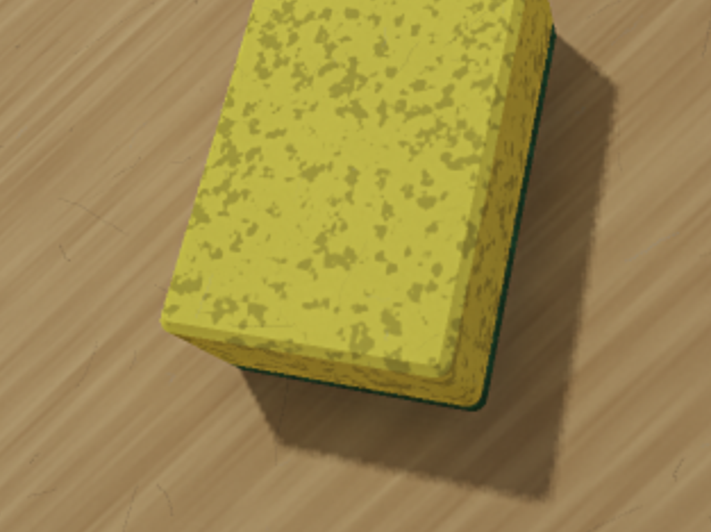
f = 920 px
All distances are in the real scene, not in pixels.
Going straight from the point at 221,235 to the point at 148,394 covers 6 centimeters.
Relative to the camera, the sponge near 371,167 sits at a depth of 20 centimeters.
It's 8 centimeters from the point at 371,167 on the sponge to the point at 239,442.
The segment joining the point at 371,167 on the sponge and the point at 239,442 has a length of 8 centimeters.
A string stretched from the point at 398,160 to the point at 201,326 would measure 6 centimeters.
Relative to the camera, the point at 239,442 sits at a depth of 23 centimeters.
